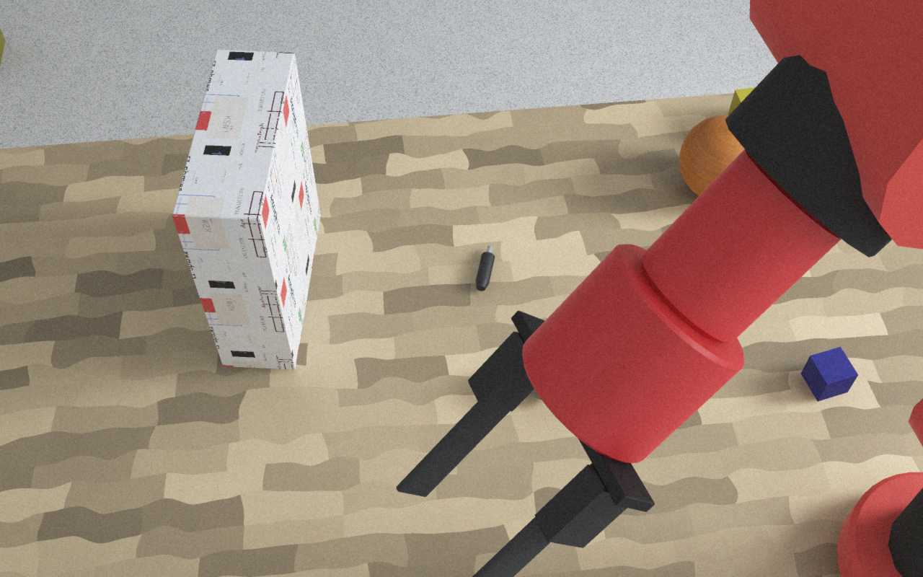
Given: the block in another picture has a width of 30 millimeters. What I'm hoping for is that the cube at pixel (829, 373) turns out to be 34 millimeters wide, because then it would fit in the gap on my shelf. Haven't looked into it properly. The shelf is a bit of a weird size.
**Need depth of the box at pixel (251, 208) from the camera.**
I'd estimate 733 millimeters.

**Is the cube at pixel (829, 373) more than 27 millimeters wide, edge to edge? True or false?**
True.

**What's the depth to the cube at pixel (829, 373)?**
The cube at pixel (829, 373) sits about 860 millimeters away.

